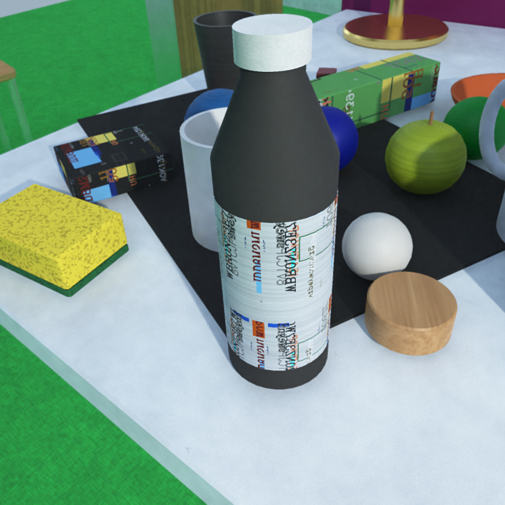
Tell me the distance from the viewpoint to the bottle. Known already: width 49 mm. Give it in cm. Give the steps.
True span = 4.9 cm (as stated)
Edges: (213, 198), (336, 204)
Apparent span = √((336 - 213)² + (204 - 198)²) = 123 px
Focal length ≈ 530 px
Distance = focal length · true span / apparent span = 530 · 4.9 / 123 = 21.1 cm
